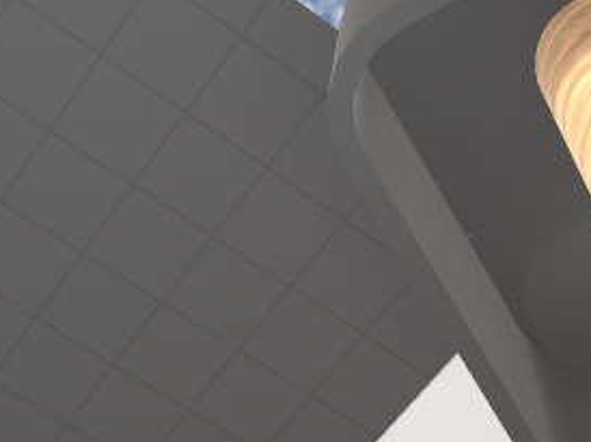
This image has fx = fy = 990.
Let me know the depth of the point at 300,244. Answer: 31.3 cm.
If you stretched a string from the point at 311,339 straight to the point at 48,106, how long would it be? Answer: 11 cm.
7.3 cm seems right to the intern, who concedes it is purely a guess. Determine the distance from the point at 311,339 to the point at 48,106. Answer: 11 cm.
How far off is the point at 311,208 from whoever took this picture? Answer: 30.7 cm.
